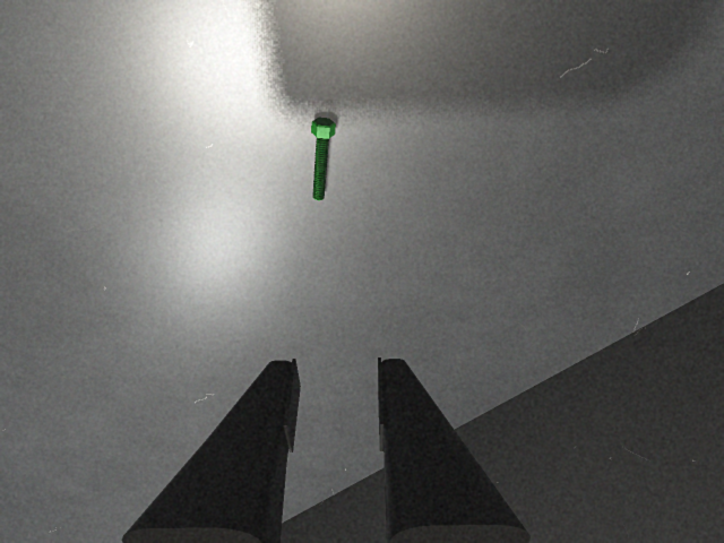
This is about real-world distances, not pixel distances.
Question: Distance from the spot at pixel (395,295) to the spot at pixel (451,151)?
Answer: Roughly 9.9cm.

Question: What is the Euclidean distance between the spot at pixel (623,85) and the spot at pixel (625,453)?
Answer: Somewhere around 47.8cm.

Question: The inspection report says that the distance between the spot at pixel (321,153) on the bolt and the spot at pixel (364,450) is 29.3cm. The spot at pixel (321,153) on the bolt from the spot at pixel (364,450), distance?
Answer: Straight line: 29.3cm.

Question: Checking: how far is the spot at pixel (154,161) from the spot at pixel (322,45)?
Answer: Straight line: 9.7cm.

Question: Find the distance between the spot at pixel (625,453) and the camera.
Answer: 53.8cm.

